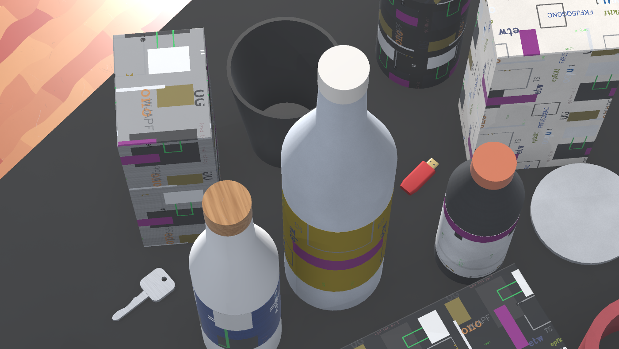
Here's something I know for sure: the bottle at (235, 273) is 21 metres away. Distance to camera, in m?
That 21 metres doesn't fit this picture. I'd estimate 0.885 metres.
